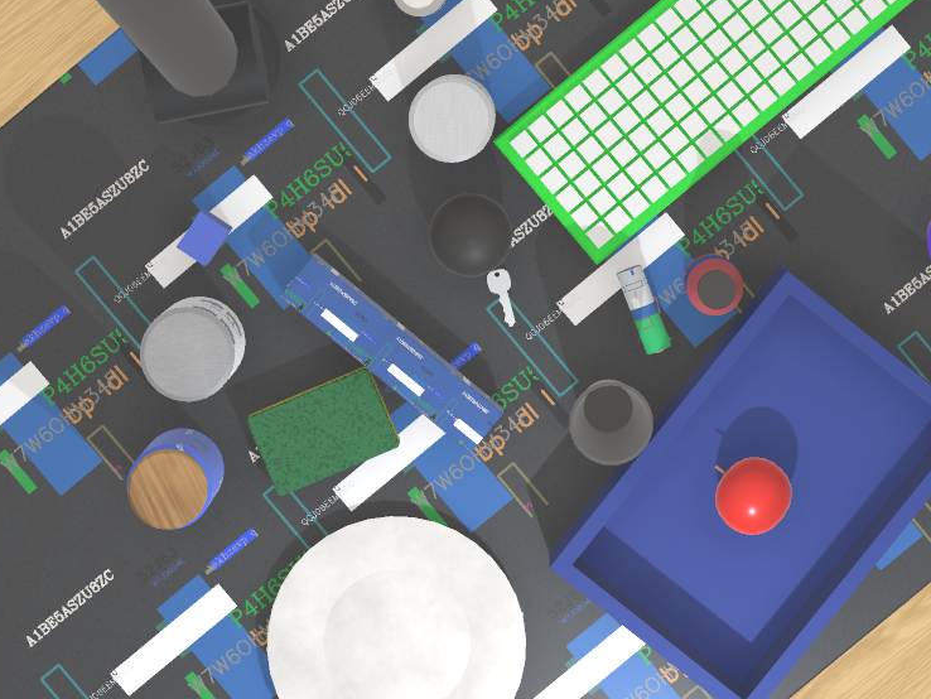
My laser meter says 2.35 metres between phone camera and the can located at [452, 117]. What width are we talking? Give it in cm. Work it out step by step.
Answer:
Depth: about 235.0 cm (your figure)
Opposite edges: (409, 118), (495, 118)
Size in the image = 495 - 409 = 86 px
Focal length: about 3570 px
Physical size = depth * size in the image / focal length = 235.0 * 86 / 3570 = 5.7 cm
